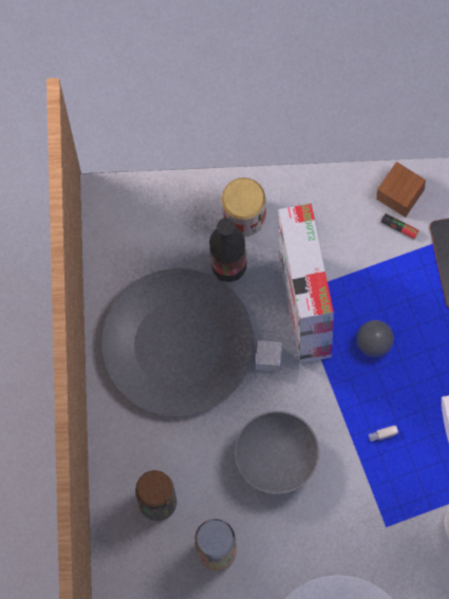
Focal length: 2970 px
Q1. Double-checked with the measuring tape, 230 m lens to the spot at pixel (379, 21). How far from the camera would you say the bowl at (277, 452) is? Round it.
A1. 5 m from the camera.

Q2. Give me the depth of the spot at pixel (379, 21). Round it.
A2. I think there's been a mix-up: it looks like 5.9 m, not 230 m.

